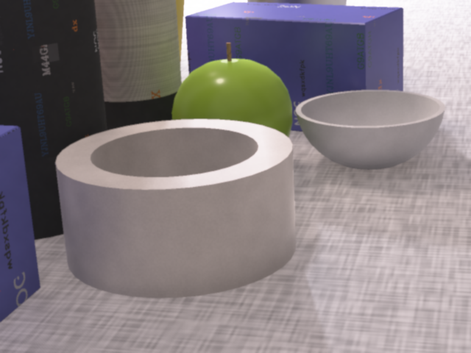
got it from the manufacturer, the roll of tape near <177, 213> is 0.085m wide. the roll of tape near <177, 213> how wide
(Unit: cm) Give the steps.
Real span ≈ 8.5 cm (your figure)
So the width is 8.5 cm.
